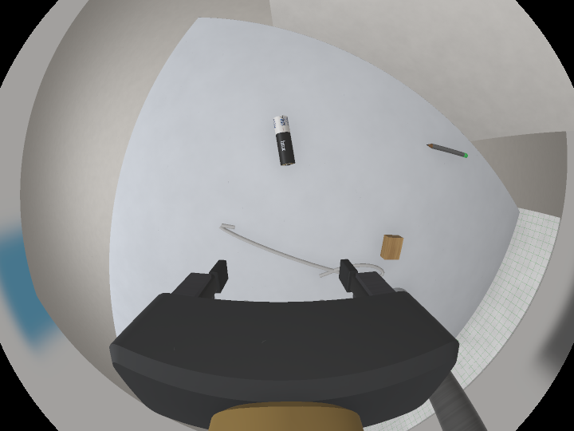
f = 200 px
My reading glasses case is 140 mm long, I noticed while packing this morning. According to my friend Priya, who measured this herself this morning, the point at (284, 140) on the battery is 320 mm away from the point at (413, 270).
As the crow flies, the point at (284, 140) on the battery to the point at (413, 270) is 320 mm.
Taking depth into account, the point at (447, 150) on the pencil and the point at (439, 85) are 453 mm apart.
